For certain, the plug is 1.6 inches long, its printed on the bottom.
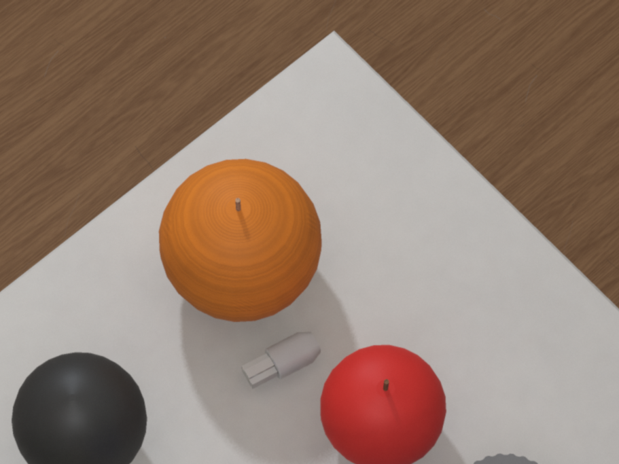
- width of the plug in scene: 0.7 inches
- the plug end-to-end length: 1.6 inches
